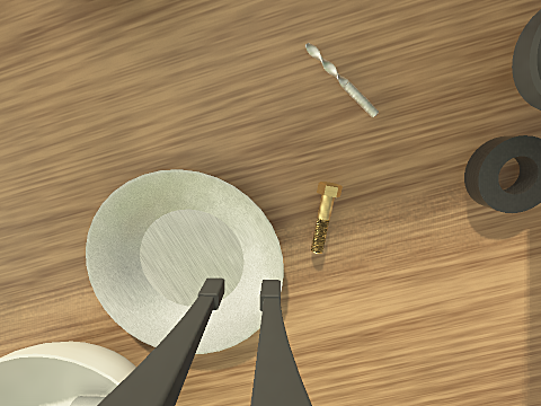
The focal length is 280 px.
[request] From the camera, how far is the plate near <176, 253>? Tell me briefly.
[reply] The plate near <176, 253> sits 27.3 centimeters from the camera.
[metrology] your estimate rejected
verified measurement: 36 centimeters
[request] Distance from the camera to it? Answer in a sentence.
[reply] The z-distance from the camera to the plate near <176, 253> is 36 centimeters.
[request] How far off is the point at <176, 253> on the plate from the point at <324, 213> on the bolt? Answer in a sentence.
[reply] The point at <324, 213> on the bolt and the point at <176, 253> on the plate are 19.5 centimeters apart.
